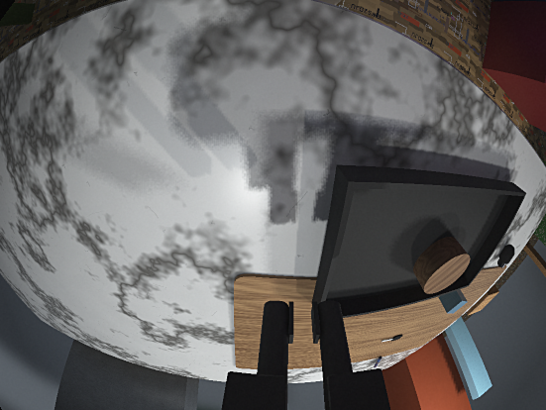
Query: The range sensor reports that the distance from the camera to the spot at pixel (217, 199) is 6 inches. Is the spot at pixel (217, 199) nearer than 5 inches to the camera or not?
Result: no
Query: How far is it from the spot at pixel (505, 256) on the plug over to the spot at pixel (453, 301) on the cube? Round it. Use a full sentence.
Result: The 3D distance between the spot at pixel (505, 256) on the plug and the spot at pixel (453, 301) on the cube comes to 5 inches.
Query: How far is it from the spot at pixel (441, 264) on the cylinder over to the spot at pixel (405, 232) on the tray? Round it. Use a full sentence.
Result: The segment joining the spot at pixel (441, 264) on the cylinder and the spot at pixel (405, 232) on the tray has a length of 2 inches.
